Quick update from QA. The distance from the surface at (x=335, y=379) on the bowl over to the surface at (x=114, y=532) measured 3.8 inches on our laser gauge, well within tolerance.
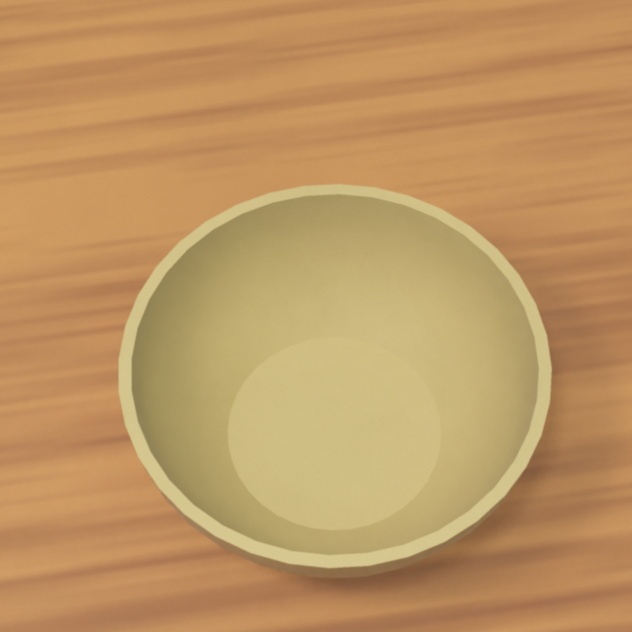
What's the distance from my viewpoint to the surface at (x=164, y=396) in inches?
22.3 inches
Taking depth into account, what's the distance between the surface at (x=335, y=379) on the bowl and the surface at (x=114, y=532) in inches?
3.8 inches
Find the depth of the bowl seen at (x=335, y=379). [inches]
23.4 inches
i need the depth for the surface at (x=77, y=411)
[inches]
23.4 inches
